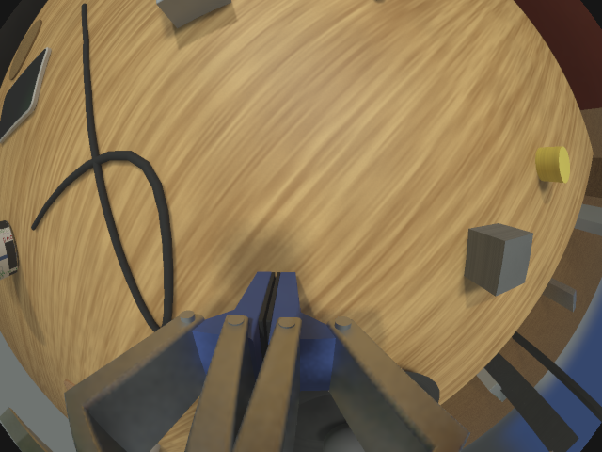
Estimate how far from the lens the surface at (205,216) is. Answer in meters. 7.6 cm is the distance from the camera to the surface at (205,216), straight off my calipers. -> 0.076
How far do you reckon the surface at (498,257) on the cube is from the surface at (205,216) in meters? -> 0.111
